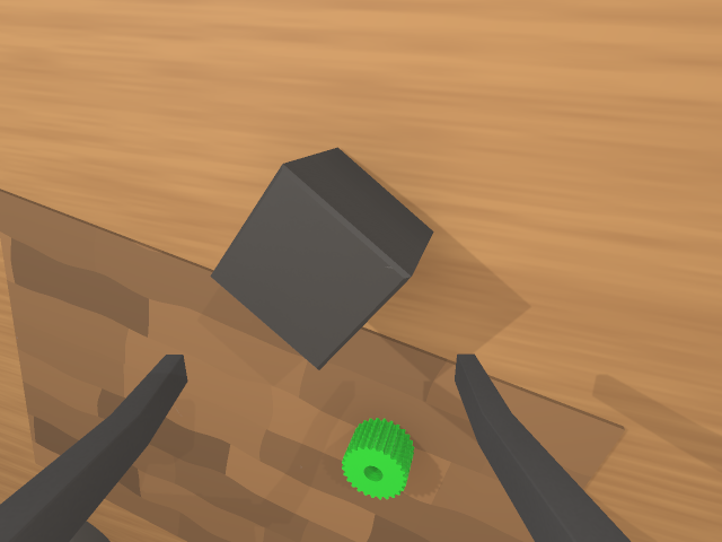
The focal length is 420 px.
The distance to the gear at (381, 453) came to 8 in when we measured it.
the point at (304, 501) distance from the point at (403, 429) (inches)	4
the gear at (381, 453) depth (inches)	8
